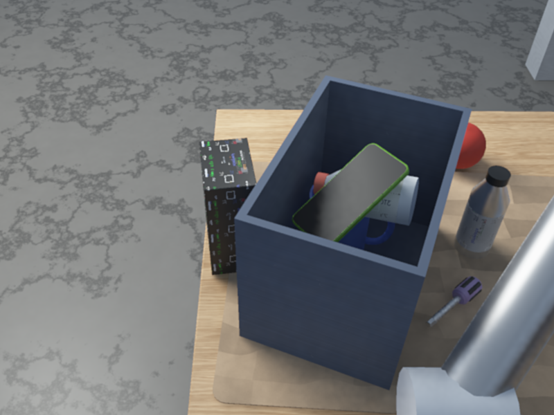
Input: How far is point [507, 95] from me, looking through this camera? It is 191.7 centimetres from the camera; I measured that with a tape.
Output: 191.7 centimetres
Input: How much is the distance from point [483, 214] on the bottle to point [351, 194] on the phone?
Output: 17.3 centimetres
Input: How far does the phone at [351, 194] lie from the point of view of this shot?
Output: 56.4 centimetres
